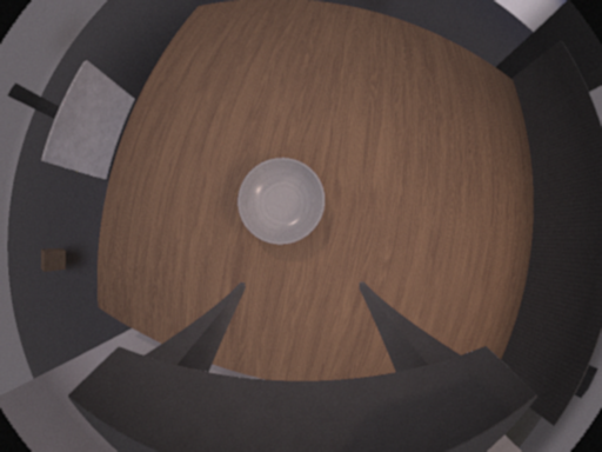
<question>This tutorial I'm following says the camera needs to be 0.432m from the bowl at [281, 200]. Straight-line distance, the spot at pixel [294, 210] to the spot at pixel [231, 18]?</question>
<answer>roughly 0.63m</answer>
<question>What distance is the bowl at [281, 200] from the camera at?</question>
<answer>roughly 0.392m</answer>
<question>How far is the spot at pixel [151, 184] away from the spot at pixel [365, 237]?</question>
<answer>roughly 0.468m</answer>
